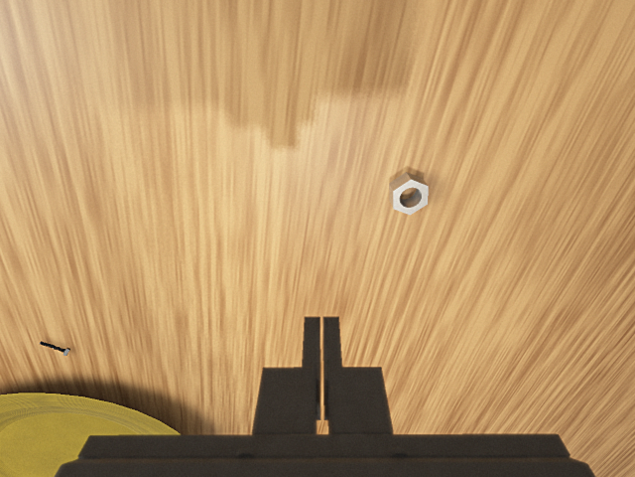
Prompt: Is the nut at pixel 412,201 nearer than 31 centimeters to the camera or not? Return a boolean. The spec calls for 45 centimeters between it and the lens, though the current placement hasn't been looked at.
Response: True

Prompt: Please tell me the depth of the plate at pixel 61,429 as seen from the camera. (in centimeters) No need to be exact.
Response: Around 32 centimeters

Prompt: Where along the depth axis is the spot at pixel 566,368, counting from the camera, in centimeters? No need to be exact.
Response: Around 33 centimeters

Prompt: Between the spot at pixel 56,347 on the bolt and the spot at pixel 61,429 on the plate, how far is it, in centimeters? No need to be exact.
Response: Around 10 centimeters

